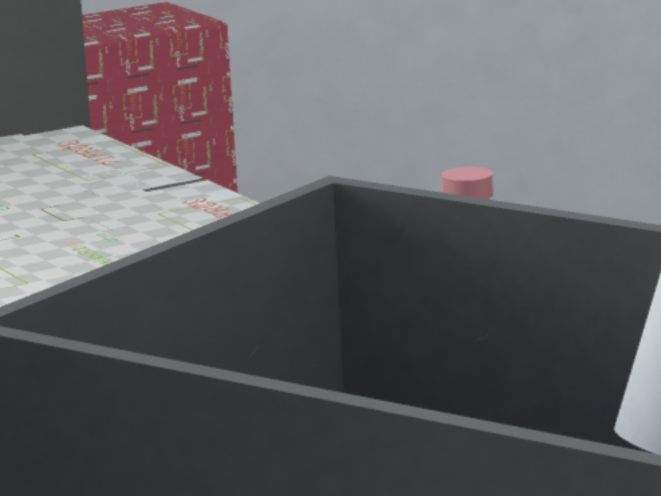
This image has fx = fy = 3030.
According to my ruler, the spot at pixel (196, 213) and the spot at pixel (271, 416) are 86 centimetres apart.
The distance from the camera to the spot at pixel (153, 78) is 310 centimetres.
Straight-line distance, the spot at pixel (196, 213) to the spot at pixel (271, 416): 86 centimetres.
